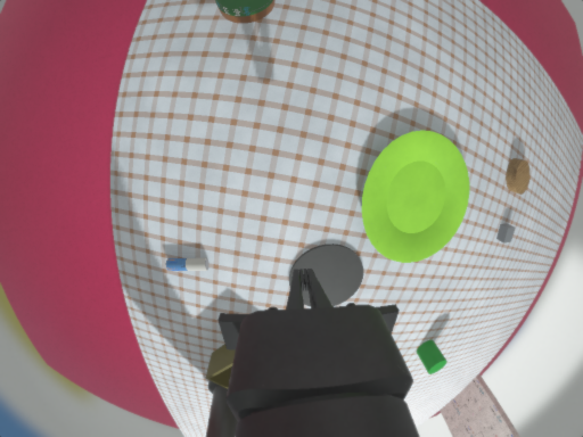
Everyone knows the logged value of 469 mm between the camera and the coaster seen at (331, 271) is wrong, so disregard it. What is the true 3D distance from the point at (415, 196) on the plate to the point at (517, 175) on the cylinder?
199 mm
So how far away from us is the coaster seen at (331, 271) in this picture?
251 mm
